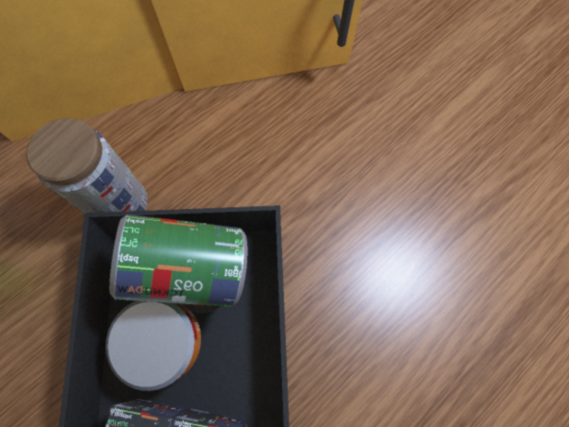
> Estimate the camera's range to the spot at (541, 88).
Approximately 566 mm
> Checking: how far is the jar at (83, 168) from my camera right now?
Approximately 366 mm
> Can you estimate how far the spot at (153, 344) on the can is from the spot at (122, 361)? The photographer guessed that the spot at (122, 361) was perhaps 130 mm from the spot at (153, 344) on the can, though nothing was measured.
Approximately 32 mm
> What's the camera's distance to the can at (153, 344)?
Approximately 393 mm
